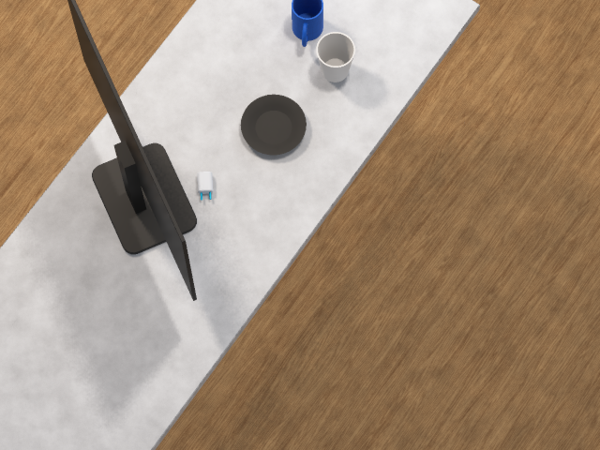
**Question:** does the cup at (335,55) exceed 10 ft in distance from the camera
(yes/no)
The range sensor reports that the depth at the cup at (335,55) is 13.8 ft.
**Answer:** Yes.

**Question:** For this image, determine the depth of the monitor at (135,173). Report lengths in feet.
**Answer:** 12.8 ft.

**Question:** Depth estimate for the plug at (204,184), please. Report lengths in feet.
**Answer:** 13.5 ft.

